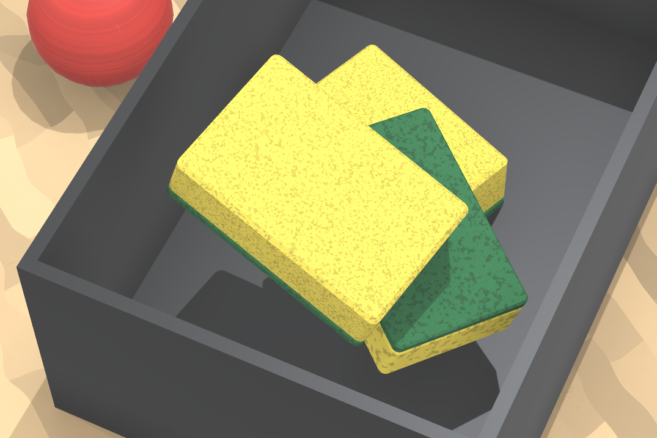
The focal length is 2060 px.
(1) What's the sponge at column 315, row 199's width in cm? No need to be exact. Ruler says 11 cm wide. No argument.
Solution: 11 cm
